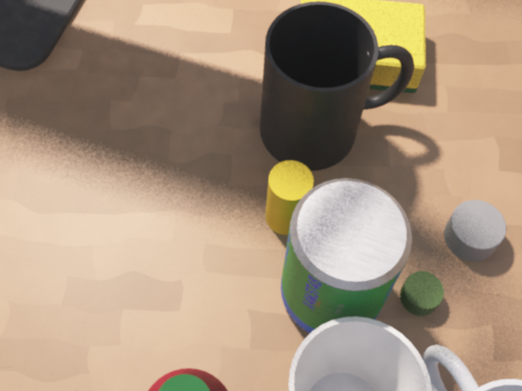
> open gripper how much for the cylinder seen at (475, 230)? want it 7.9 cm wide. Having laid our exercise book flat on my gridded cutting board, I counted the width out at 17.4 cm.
Approx. 3.8 cm
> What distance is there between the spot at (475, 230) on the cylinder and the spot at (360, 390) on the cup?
Approx. 14.2 cm
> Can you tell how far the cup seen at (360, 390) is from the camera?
Approx. 51.8 cm
